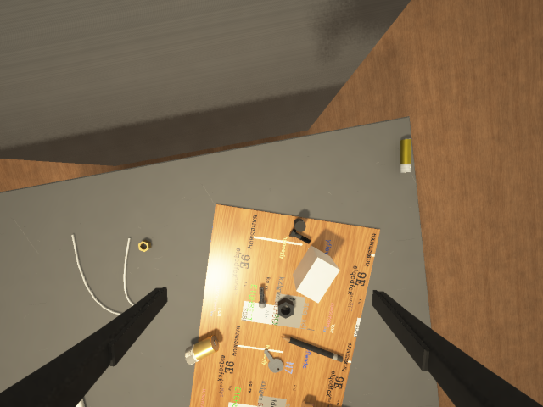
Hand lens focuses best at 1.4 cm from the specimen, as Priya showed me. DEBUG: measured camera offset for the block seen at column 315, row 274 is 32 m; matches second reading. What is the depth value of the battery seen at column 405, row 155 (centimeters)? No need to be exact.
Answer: around 34 cm
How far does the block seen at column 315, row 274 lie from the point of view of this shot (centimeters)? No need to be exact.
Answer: 32 m can't be right. It looks like about 32 cm.
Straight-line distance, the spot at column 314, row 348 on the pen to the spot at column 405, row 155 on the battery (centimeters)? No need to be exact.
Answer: around 35 cm
